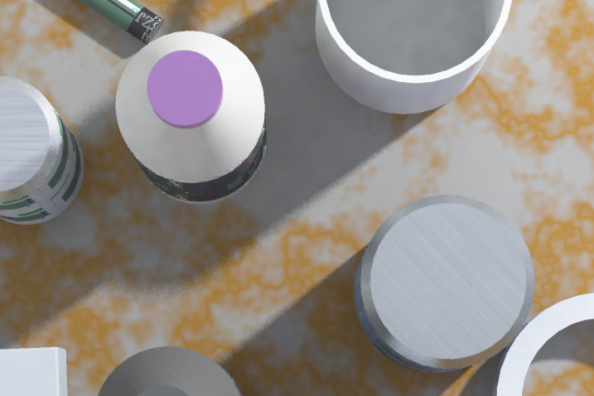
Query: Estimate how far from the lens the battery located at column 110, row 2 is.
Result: Looks like 119.2 centimeters.
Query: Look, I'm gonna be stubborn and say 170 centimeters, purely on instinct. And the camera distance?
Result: Around 119.2 centimeters.
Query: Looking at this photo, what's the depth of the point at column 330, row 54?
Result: Its depth is about 114.6 centimeters.
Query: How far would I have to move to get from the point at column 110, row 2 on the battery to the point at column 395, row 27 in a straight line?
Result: Just about 13.3 centimeters.
